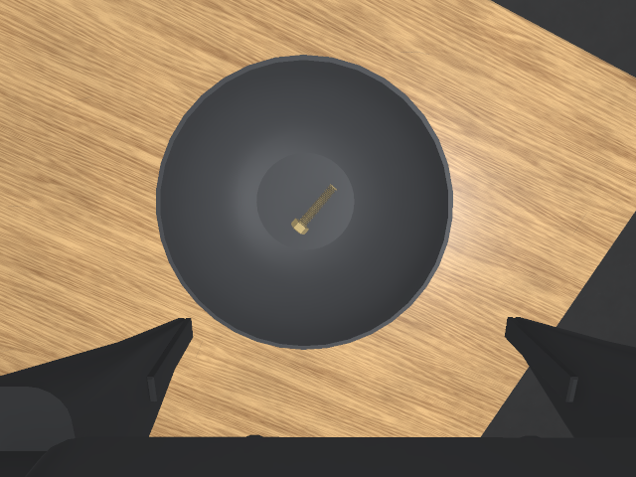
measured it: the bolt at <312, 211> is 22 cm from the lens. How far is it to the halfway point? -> 11 cm.
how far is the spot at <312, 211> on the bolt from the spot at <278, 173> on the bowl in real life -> 3 cm.
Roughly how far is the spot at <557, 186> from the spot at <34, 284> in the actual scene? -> 32.9 cm.
